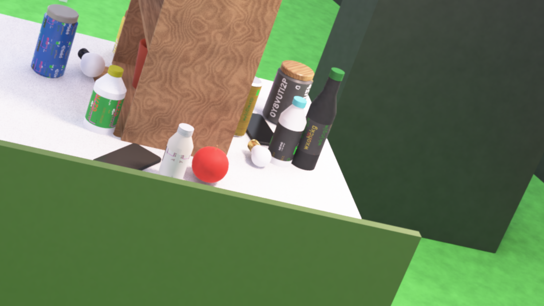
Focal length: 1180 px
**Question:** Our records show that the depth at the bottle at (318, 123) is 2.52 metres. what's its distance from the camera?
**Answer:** It's 2.52 metres.

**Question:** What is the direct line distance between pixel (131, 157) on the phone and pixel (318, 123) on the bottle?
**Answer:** It comes to 0.43 metres.

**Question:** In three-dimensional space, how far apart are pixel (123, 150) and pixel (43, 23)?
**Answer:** It comes to 0.37 metres.

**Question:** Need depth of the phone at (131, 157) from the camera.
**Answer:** Depth: 2.33 metres.

